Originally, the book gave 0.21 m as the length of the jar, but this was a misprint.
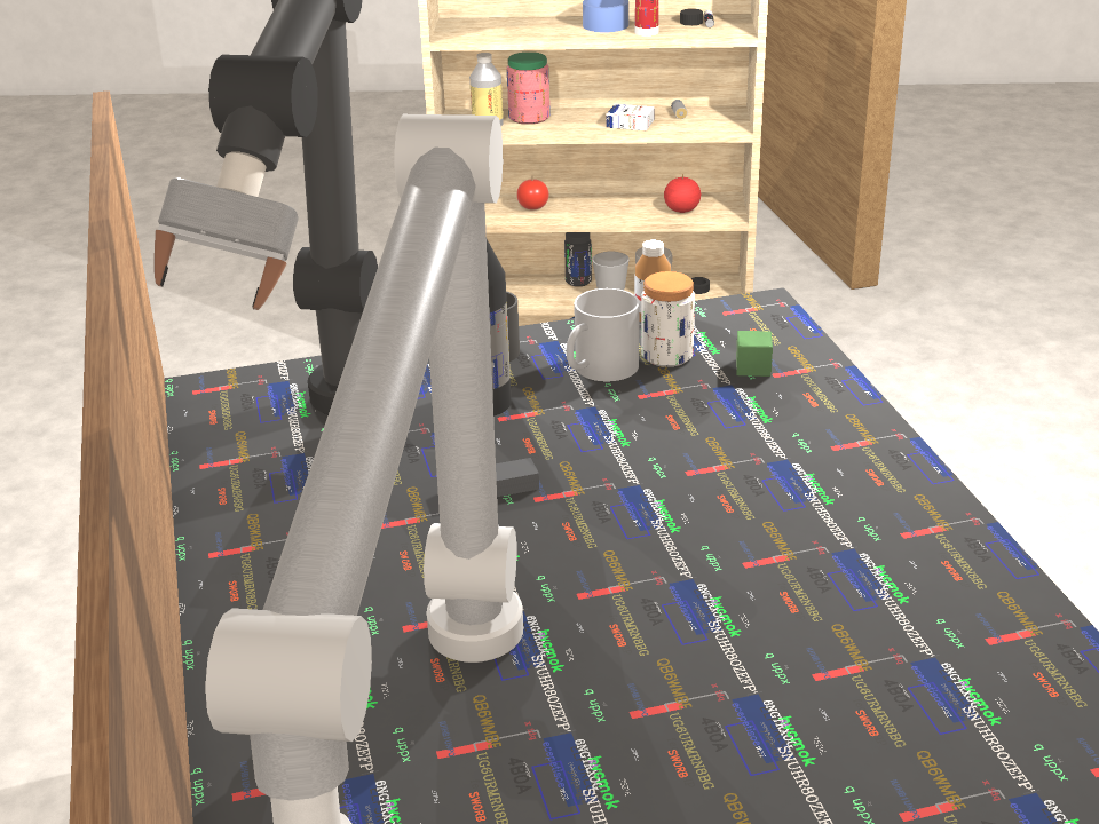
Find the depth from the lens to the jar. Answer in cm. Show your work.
Real size ≈ 12.8 cm
Edge pixels: (666, 366), (669, 271)
Size in the image = √((669 - 666)² + (366 - 271)²) = 95 px
Focal length ≈ 1440 px
Depth = focal length · real size / size in the image = 1440 · 12.8 / 95 = 194.0 cm
